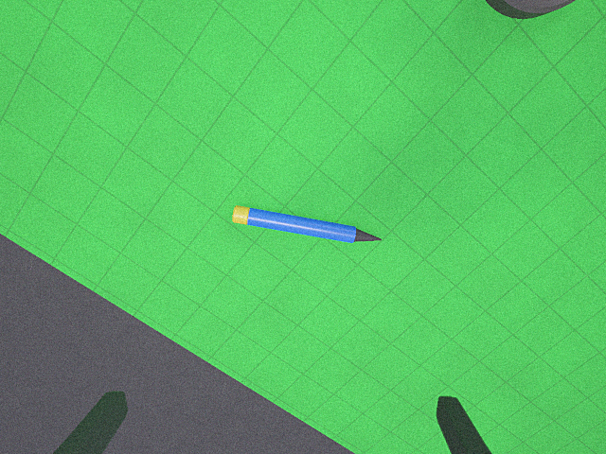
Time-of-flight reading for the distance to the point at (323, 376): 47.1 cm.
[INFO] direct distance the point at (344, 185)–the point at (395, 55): 14 cm.
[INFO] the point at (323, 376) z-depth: 47.1 cm.
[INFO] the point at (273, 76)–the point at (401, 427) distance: 51.7 cm.
